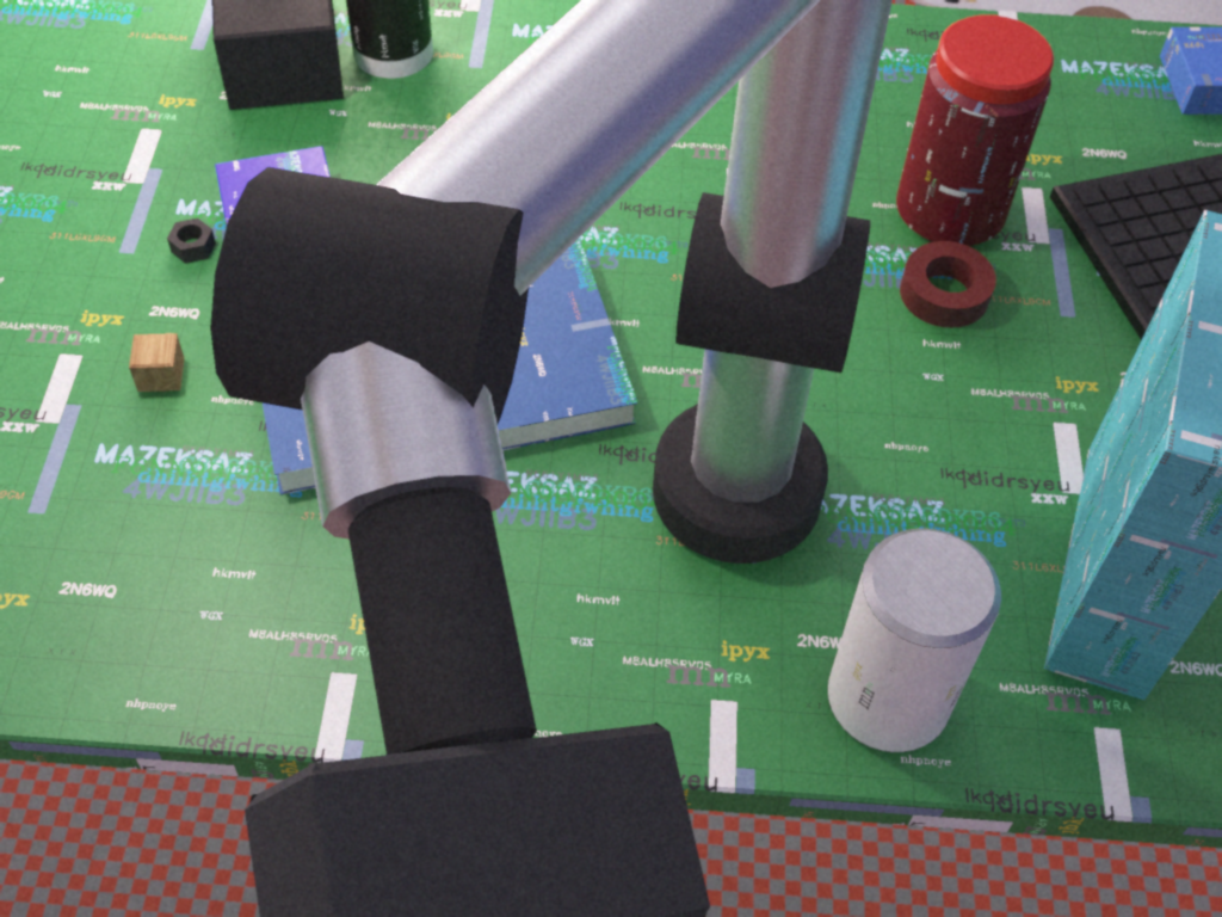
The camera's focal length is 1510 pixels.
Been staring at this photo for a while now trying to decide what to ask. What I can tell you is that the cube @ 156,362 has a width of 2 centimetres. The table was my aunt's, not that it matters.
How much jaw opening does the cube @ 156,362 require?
2 centimetres
